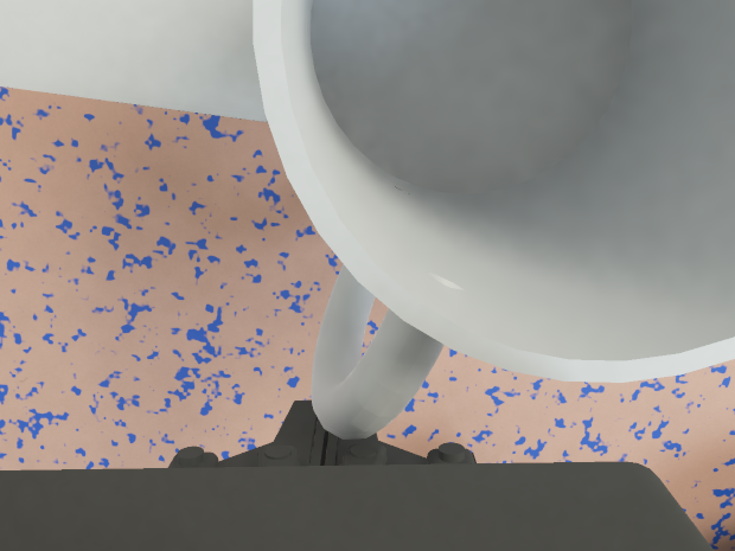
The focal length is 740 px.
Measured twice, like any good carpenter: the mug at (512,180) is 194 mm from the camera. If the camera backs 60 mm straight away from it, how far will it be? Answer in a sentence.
Going by the figure you gave, it's 254 mm.
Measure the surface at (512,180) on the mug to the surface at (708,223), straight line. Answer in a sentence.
As the crow flies, the surface at (512,180) on the mug to the surface at (708,223) is 77 mm.
